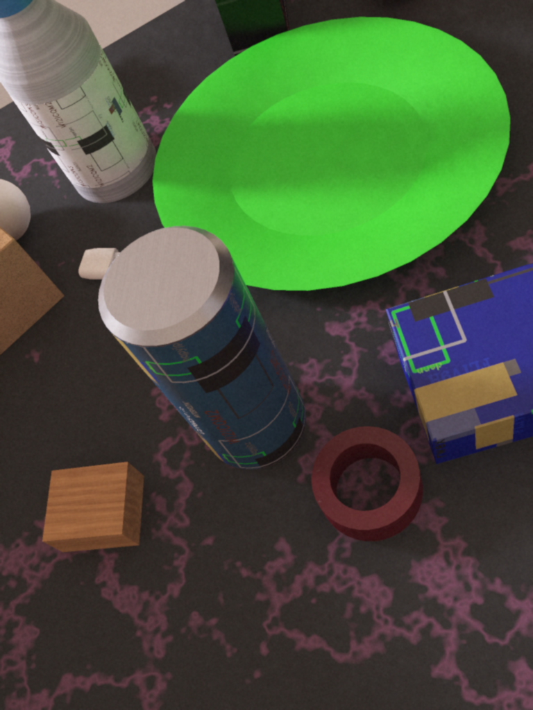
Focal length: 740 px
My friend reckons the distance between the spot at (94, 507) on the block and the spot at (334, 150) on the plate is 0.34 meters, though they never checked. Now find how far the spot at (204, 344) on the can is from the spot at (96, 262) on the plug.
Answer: 0.211 meters.
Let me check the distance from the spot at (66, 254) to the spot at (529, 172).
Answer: 0.285 meters.
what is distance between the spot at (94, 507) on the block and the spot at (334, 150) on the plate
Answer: 0.254 meters.
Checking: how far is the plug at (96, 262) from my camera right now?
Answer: 0.455 meters.
